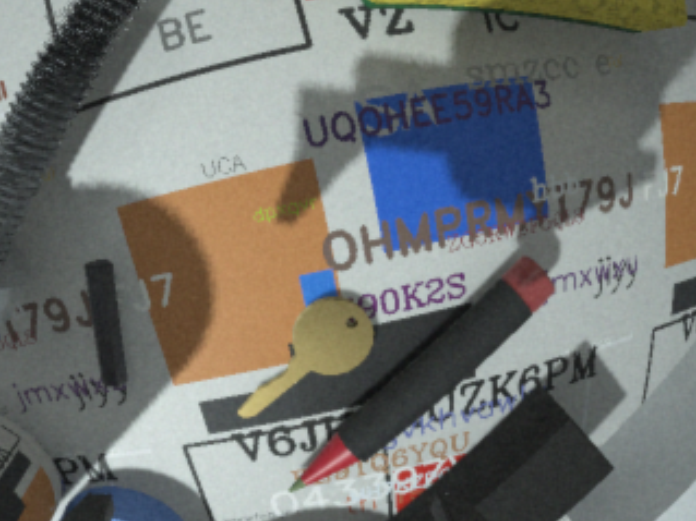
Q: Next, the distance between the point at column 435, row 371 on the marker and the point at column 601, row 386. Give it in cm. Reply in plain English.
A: Just about 9.2 cm.
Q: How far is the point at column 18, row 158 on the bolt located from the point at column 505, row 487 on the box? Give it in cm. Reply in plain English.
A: Roughly 19.1 cm.
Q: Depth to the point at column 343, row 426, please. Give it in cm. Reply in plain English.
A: 16.6 cm from the camera.
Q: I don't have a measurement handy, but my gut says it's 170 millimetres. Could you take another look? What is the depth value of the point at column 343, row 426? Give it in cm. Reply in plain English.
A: I'd estimate 16.6 cm.
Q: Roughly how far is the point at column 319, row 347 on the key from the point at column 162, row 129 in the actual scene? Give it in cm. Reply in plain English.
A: The distance is about 8.6 cm.
